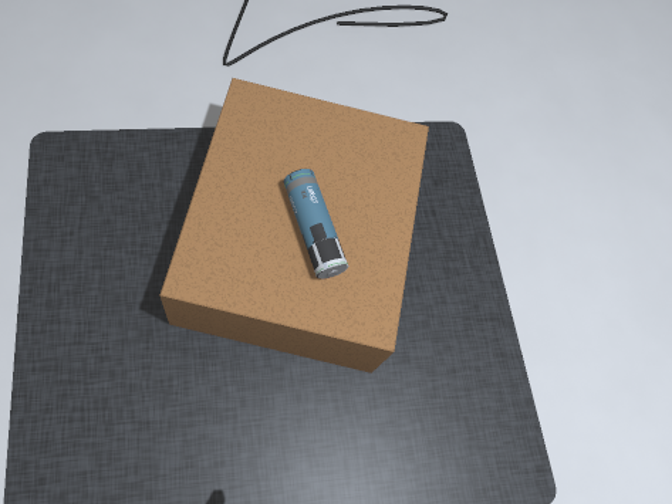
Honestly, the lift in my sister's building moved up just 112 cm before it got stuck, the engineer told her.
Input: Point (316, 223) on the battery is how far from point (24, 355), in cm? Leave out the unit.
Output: 22
